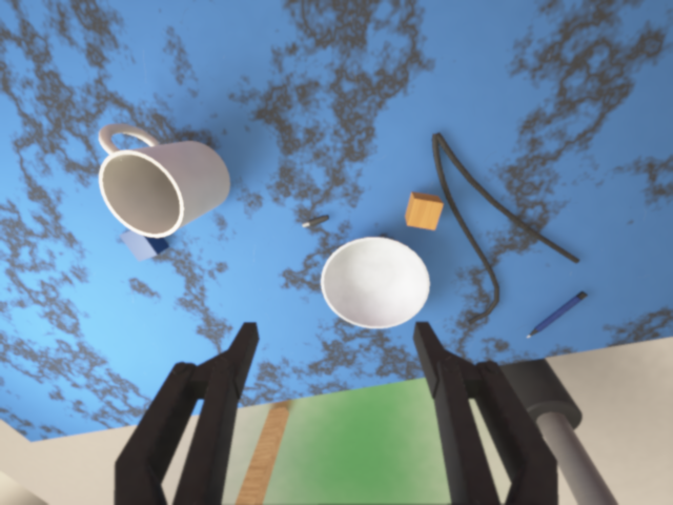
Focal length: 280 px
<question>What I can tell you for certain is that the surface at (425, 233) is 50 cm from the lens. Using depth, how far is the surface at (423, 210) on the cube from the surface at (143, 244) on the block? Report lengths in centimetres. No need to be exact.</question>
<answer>53 cm</answer>
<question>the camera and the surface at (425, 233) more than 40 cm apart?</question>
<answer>yes</answer>
